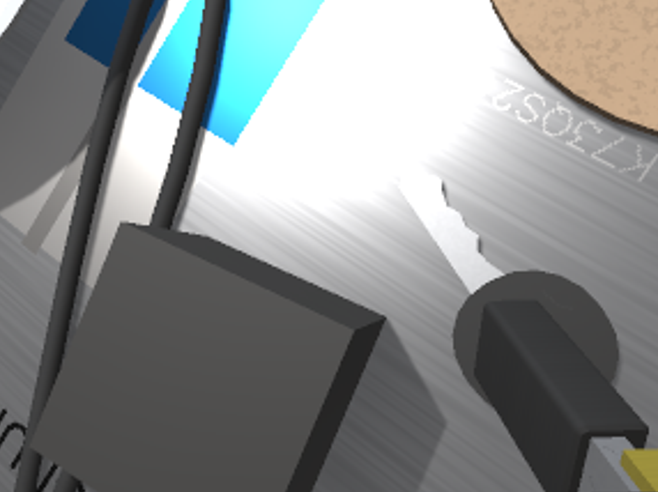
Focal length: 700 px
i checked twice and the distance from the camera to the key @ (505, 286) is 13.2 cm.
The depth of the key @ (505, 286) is 13.2 cm.
